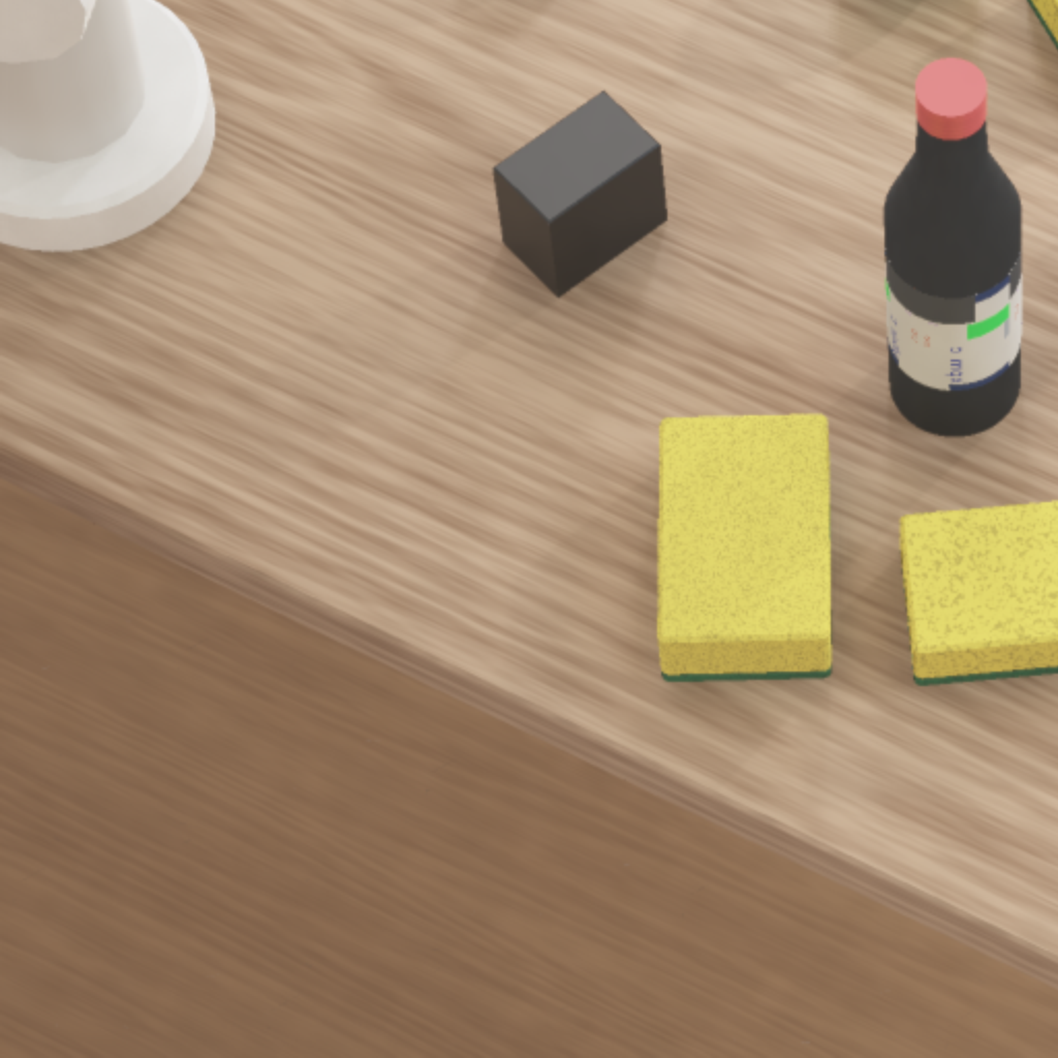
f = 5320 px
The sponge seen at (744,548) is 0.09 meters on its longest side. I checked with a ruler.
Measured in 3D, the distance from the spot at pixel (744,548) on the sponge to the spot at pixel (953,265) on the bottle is 0.12 meters.
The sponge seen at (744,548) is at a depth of 1.75 meters.
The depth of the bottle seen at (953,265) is 1.72 meters.
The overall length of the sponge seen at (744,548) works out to 0.09 meters.
